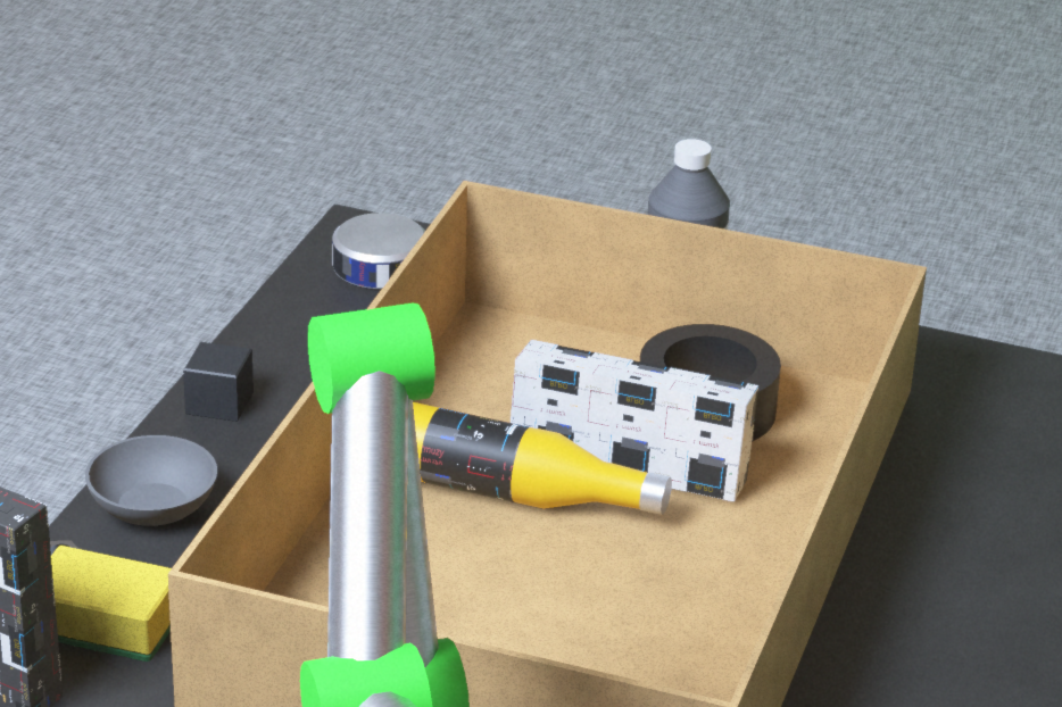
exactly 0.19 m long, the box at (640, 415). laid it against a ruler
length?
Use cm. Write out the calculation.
Physical span = 19.0 cm (from the question)
So the length is 19.0 cm.
